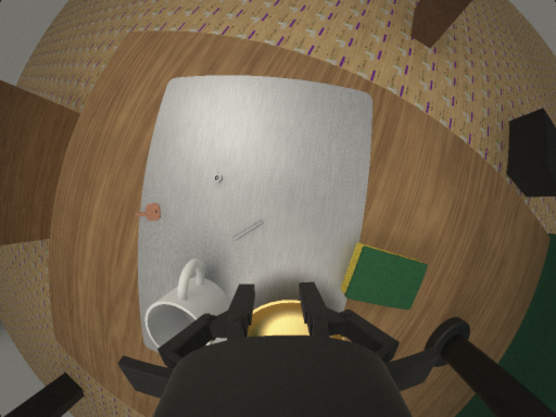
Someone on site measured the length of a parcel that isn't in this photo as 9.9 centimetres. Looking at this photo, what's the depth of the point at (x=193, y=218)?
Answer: 25 centimetres
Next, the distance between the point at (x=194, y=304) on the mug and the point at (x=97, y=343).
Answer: 35.6 centimetres
